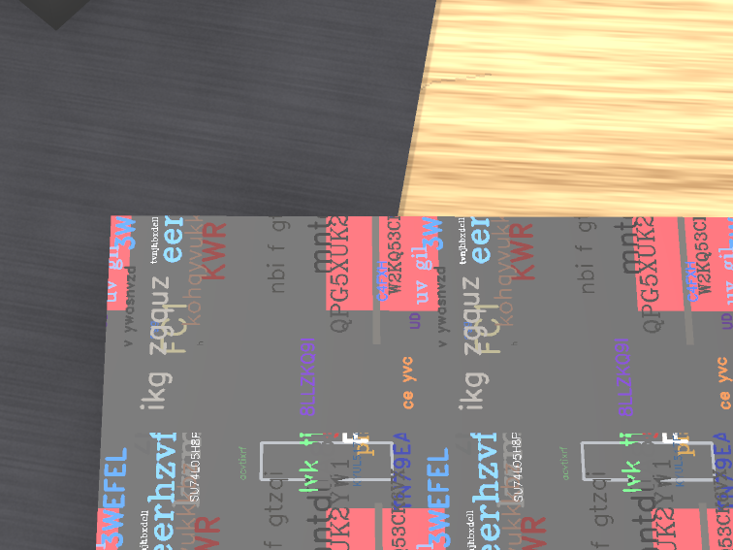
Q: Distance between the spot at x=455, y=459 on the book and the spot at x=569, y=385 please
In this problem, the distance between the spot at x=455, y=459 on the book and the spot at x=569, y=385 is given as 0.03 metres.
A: 0.03 metres
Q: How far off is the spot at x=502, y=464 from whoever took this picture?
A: 0.42 metres
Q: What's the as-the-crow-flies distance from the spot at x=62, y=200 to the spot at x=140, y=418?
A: 0.07 metres
